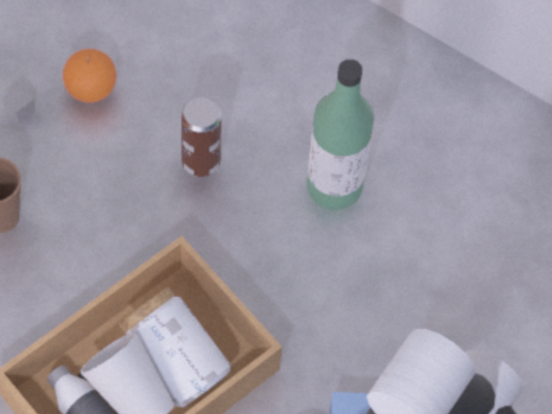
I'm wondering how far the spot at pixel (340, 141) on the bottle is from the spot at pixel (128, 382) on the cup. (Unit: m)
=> approx. 0.4m
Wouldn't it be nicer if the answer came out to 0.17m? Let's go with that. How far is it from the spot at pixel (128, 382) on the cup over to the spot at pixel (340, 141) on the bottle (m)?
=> approx. 0.4m
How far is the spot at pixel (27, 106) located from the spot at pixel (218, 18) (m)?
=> approx. 0.31m
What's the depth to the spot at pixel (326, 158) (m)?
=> approx. 2.53m
